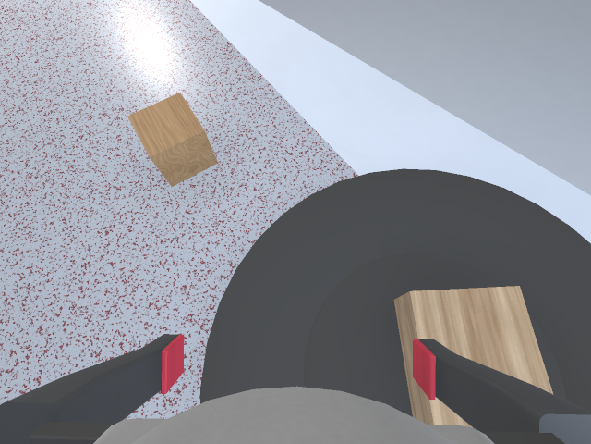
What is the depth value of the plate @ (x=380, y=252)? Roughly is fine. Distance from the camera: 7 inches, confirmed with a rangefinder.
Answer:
7 inches
